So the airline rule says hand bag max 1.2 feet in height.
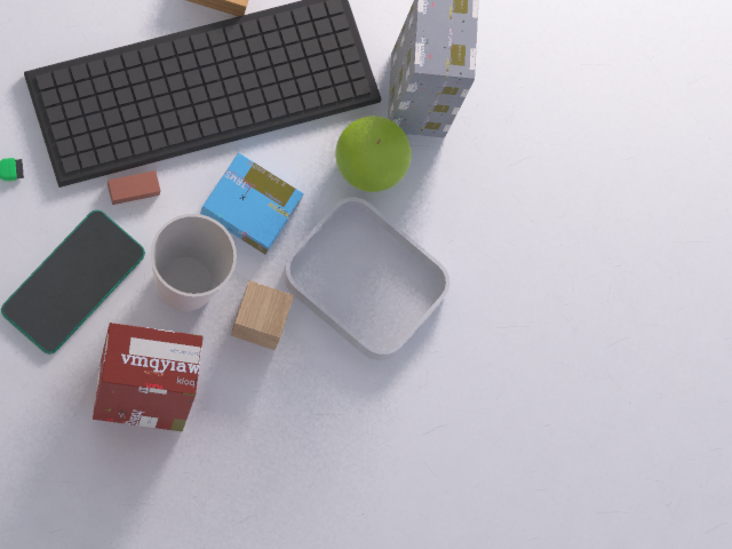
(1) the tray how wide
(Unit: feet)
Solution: Around 0.5 feet, I'd say.
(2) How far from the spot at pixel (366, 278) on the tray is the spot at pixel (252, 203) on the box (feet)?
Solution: That's roughly 0.5 feet.
